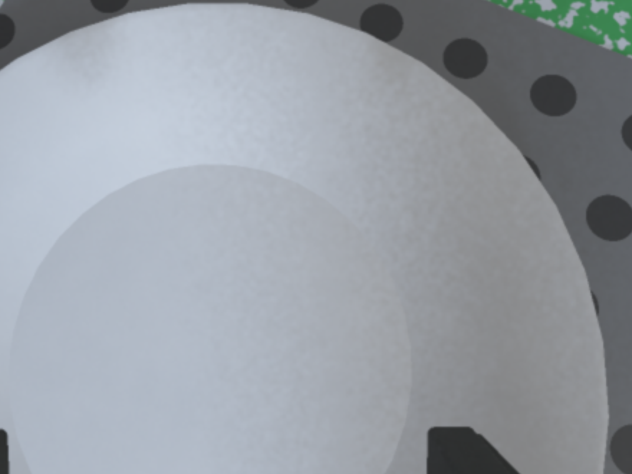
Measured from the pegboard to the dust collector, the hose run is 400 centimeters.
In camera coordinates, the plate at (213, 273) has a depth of 18.1 centimeters.
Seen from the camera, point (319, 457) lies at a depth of 17.2 centimeters.
